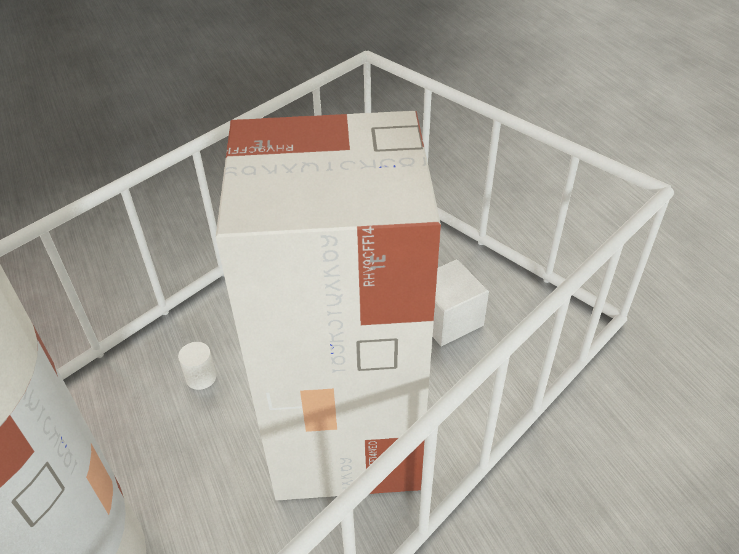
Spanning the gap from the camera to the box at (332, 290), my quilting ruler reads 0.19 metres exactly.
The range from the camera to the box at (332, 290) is 0.19 metres.
